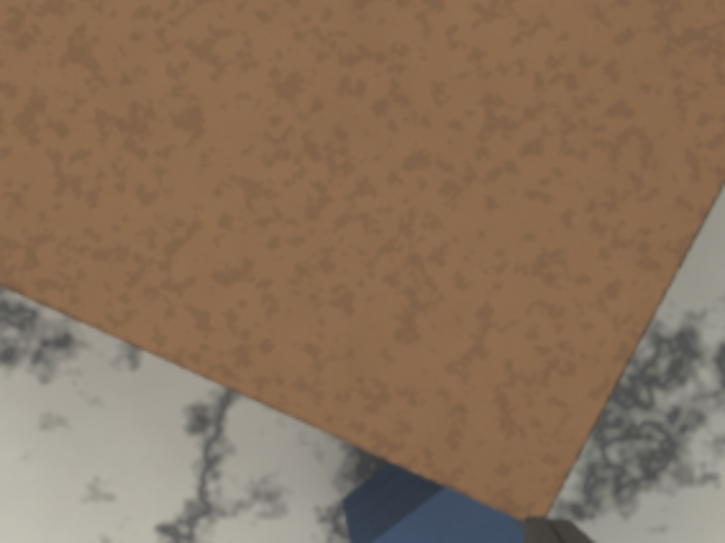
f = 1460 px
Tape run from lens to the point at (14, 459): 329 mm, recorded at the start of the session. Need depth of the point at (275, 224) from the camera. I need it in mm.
238 mm
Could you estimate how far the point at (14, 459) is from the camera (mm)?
329 mm
